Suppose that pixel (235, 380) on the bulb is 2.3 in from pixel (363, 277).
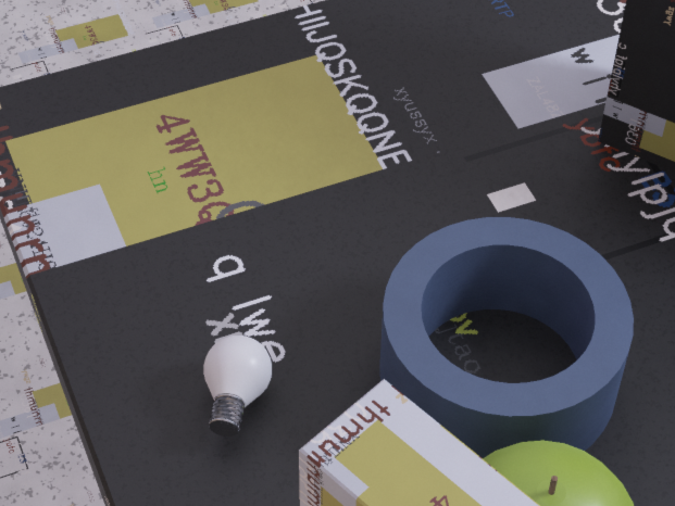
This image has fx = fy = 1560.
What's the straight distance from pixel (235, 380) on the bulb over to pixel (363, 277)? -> It comes to 2.3 in.
